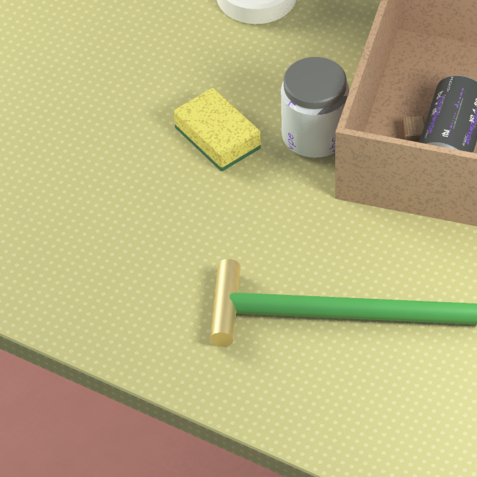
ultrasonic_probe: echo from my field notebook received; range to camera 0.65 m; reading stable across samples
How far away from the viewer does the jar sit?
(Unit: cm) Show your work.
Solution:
Actual size: about 12.2 cm
Opposite edges: (300, 154), (322, 57)
Apparent size = sqrt((322 - 300)^2 + (154 - 57)^2) = 99 px
Focal length: about 2980 px
Depth = focal length * actual size / apparent size = 2980 * 12.2 / 99 = 367.2 cm
